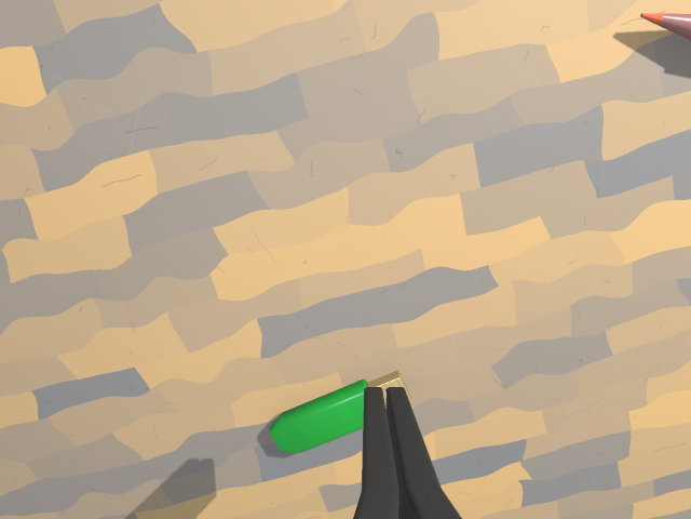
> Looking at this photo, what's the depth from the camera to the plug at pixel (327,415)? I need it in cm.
15.7
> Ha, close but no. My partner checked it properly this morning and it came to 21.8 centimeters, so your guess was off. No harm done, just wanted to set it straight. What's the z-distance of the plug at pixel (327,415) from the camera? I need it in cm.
21.8
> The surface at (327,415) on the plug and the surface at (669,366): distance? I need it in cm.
17.5
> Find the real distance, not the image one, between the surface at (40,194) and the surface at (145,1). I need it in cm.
8.8
